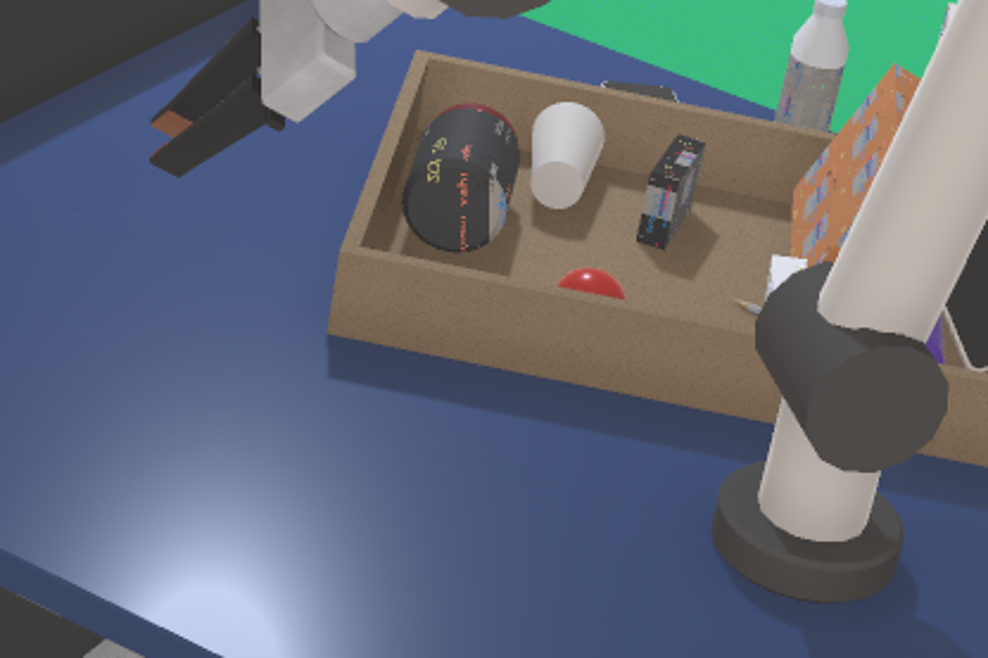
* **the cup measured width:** 0.06 m
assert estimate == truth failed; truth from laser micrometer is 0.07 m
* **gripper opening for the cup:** 0.07 m
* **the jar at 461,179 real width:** 0.1 m
